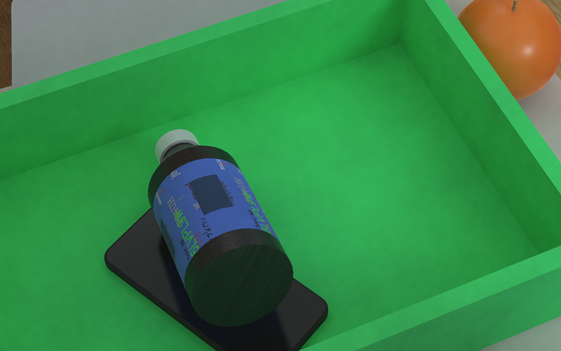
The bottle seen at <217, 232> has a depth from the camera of 63.4 cm.
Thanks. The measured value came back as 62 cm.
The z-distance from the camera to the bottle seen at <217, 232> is 62 cm.
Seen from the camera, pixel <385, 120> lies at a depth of 77.7 cm.
